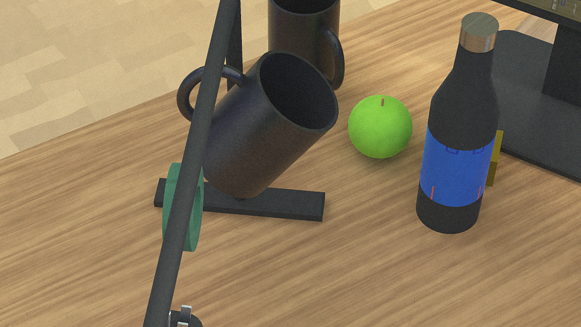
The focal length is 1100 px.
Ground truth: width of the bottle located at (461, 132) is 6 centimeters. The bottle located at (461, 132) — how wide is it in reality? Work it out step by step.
Physical size ≈ 6.0 cm, as given
So the width is 6.0 cm.
